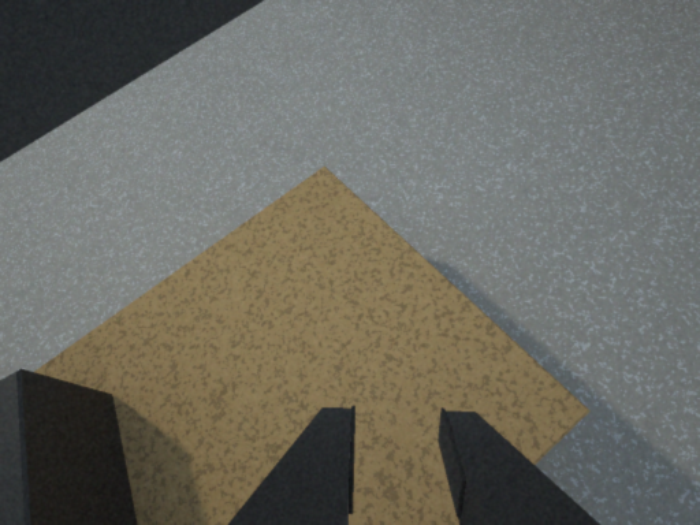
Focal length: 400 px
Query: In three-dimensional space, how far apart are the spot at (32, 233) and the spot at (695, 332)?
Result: approx 43.1 cm
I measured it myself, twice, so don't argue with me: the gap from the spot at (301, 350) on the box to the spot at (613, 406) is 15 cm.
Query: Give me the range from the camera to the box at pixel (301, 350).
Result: Depth: 15.6 cm.
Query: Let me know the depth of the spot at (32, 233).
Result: 32.2 cm.
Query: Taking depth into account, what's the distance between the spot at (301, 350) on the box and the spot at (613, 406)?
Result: 15 cm
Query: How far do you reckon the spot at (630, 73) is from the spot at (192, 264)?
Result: Straight line: 32.3 cm.
